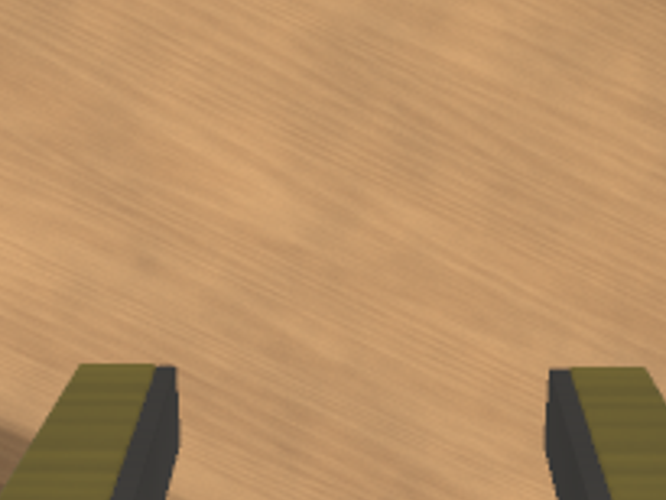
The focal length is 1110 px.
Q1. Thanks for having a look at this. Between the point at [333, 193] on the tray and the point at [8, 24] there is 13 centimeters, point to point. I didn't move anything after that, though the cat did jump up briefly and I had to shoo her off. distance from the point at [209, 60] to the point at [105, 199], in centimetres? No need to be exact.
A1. 6 centimeters

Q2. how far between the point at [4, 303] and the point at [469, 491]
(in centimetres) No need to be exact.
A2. 18 centimeters

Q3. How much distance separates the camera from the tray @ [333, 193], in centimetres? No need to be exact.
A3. 40 centimeters

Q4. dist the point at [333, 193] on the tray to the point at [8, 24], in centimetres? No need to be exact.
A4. 13 centimeters

